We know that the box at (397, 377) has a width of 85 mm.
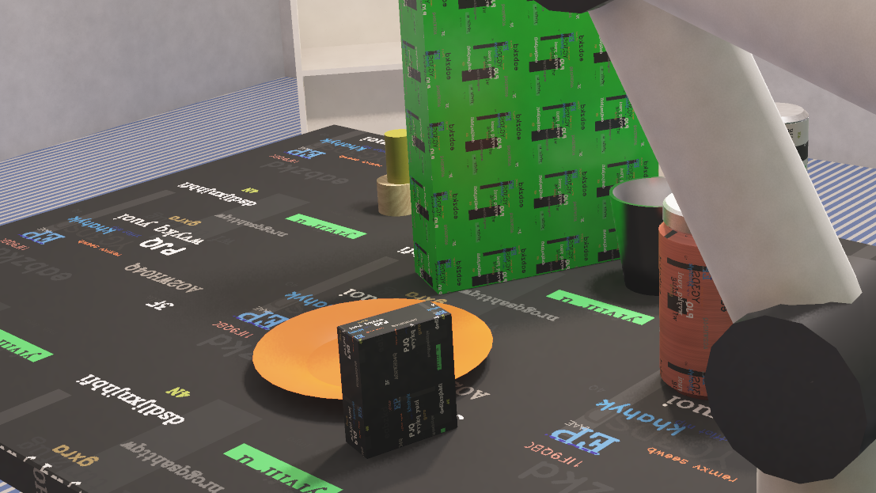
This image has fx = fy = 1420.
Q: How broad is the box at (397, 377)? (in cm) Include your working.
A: Physical span = 8.5 cm (given)
So the width is 8.5 cm.
